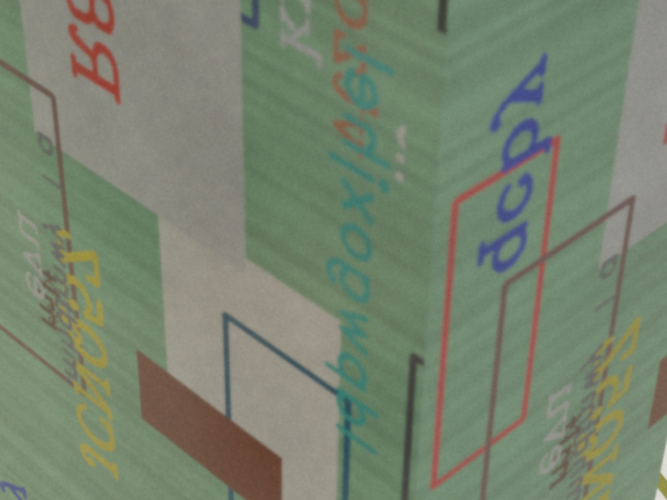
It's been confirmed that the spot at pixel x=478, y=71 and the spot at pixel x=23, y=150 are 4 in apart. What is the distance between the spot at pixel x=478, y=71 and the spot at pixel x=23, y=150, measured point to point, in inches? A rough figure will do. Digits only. 4
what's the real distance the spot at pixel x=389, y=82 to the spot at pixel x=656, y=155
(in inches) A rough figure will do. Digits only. 2
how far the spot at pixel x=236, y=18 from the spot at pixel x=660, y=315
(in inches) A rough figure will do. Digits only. 4
